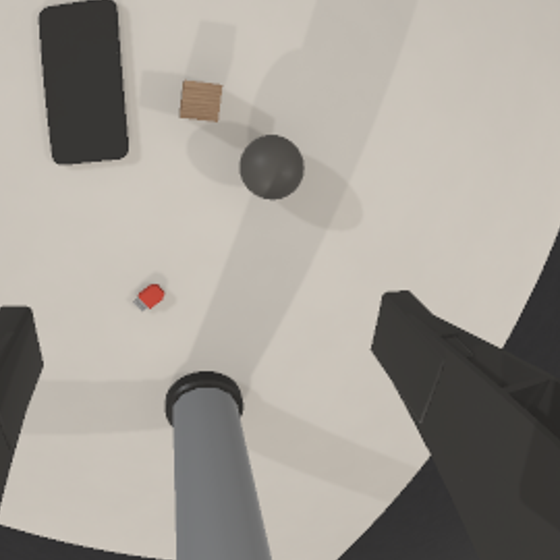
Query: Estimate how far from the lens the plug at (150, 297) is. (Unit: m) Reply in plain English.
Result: Estimated at 0.4 m.
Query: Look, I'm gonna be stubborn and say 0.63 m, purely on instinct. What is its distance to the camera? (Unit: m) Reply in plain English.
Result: The depth is 0.4 m.
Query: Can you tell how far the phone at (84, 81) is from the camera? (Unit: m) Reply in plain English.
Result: Roughly 0.3 m.
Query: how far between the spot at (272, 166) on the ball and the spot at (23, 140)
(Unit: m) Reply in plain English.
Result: Looks like 0.23 m.
